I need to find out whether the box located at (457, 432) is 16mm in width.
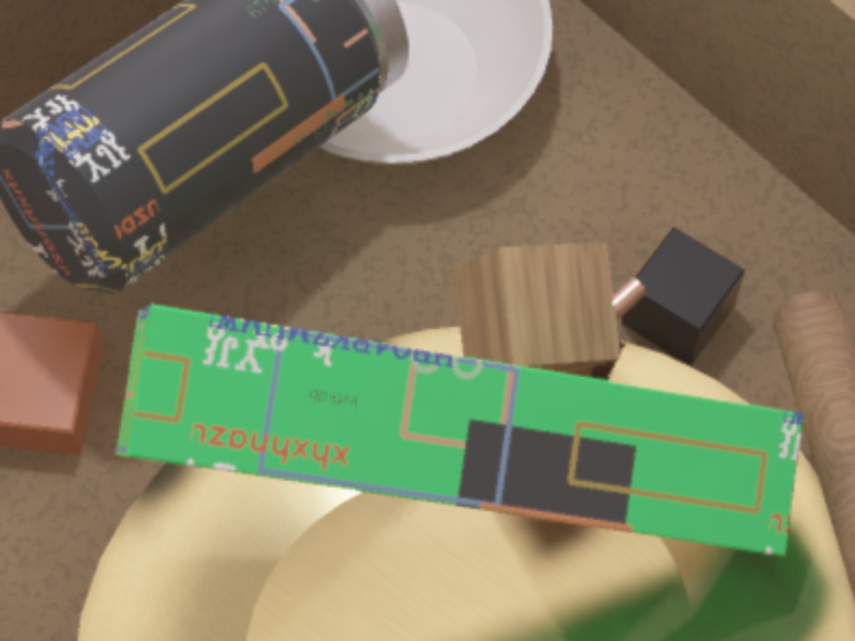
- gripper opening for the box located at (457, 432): 43mm
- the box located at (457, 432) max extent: 205mm
